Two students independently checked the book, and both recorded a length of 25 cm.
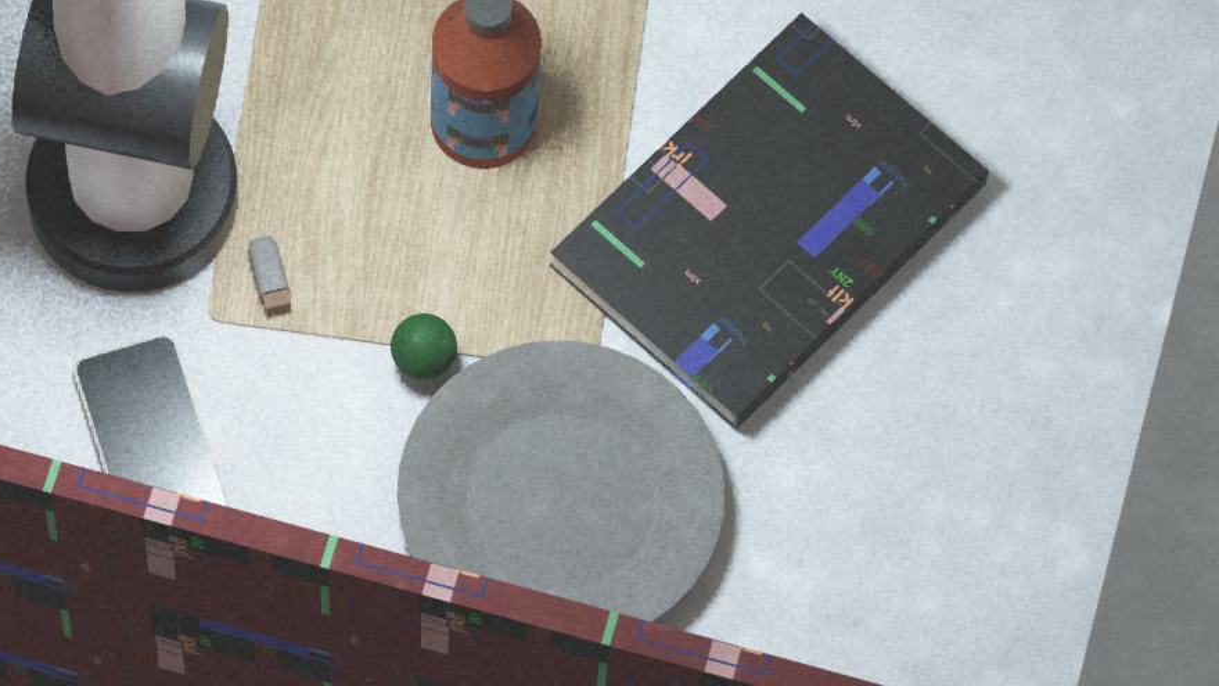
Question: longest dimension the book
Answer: Along its longest axis, the book measures 25 cm.

